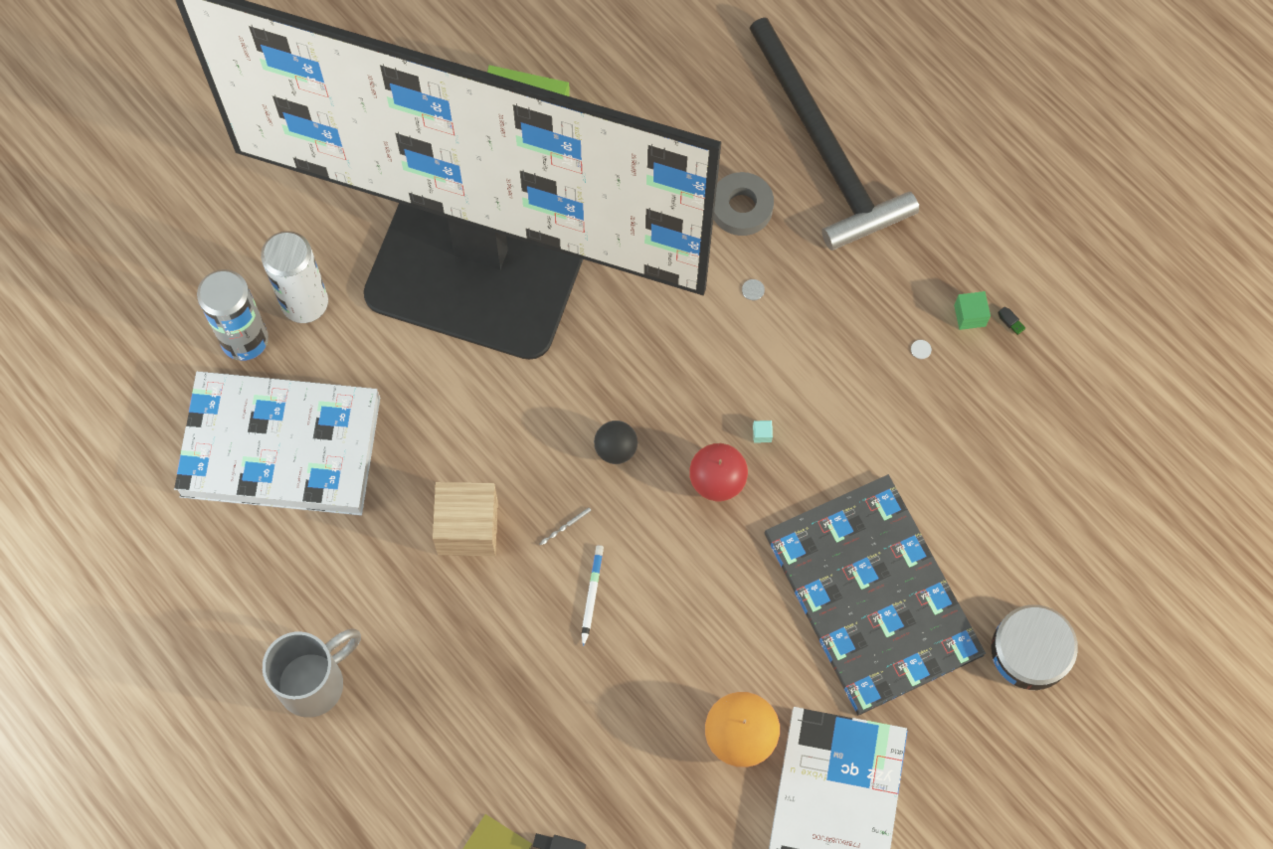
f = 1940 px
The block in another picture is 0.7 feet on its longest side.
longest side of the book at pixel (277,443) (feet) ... 0.7
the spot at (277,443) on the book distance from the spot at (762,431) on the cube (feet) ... 1.7
